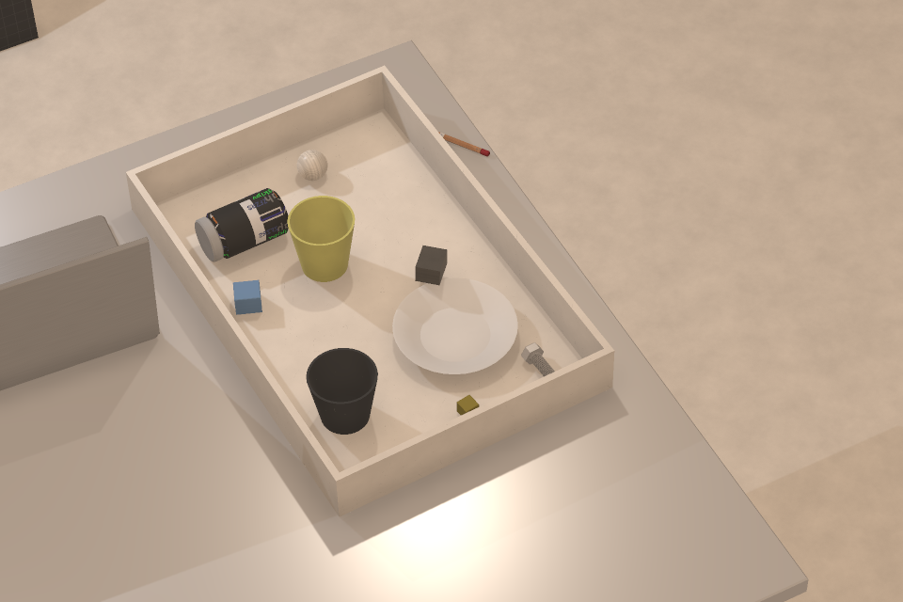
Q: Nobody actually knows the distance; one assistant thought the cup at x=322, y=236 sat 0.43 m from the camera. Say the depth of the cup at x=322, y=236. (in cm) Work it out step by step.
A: Real span ≈ 7.6 cm
Edge pixels: (293, 238), (351, 238)
Span in the image = 351 - 293 = 58 px
Focal length ≈ 2490 px
Depth = focal length × real span / span in the image = 2490 × 7.6 / 58 = 326.3 cm
